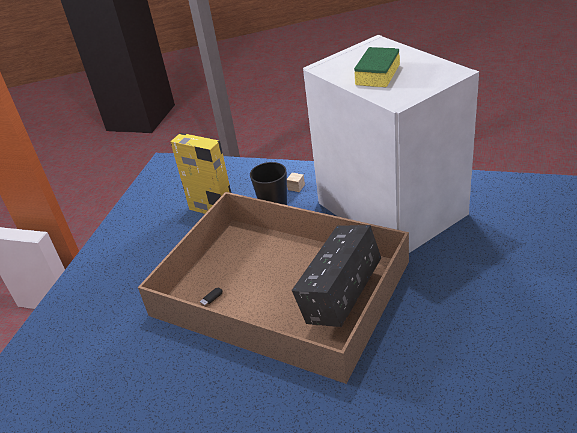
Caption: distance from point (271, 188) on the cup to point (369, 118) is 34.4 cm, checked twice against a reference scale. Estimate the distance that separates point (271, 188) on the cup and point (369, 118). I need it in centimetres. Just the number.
34.4
